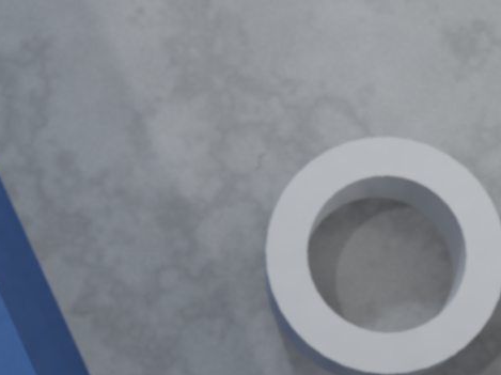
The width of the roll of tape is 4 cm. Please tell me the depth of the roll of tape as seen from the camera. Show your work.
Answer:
True size = 4.0 cm (as stated)
Opposite edges: (295, 346), (468, 172)
Apparent size = sqrt((468 - 295)**2 + (346 - 172)**2) = 245 px
Focal length ~ 1400 px
Distance = focal length * true size / apparent size = 1400 * 4.0 / 245 = 22.9 cm
